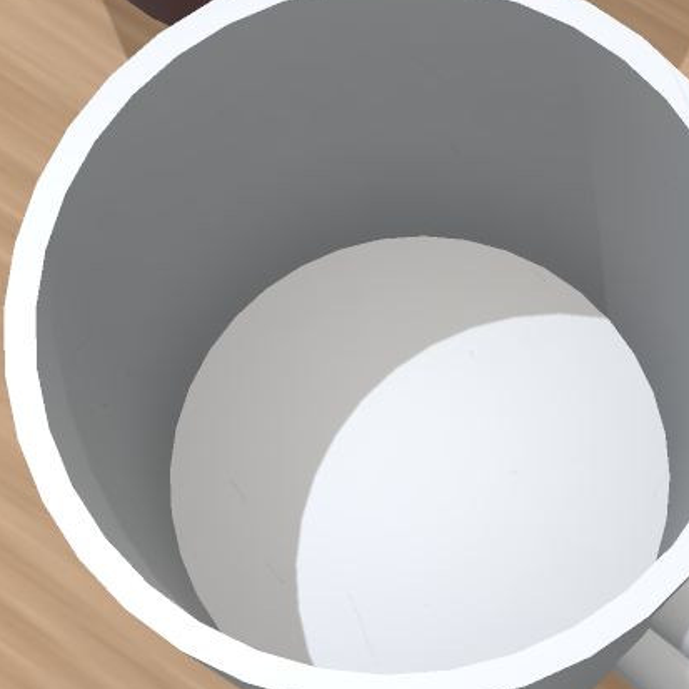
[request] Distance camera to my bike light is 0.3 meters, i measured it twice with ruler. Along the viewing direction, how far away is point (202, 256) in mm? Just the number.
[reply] 226
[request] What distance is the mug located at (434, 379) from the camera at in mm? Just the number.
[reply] 249
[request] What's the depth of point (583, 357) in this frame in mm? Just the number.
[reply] 248
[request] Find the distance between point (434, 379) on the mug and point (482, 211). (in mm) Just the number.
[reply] 25
